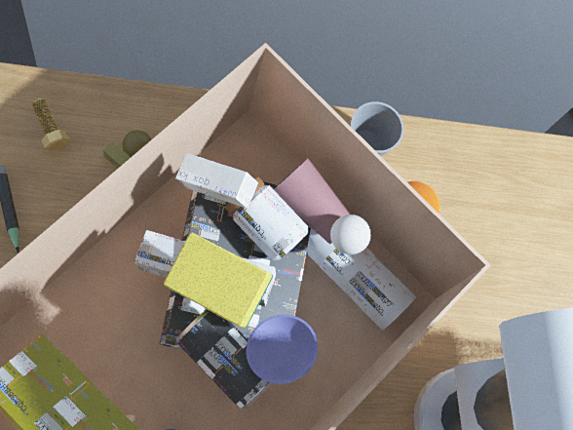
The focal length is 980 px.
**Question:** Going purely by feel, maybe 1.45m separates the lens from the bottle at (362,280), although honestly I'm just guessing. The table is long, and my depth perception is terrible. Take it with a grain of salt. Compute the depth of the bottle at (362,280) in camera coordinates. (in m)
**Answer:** Roughly 1.34m from the viewpoint.

